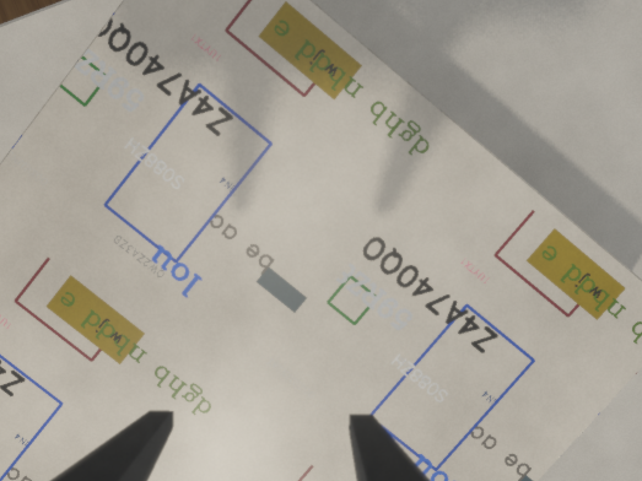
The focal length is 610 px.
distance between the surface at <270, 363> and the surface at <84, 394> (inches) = 3
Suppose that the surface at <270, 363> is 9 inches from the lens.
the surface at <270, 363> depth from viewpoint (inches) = 9
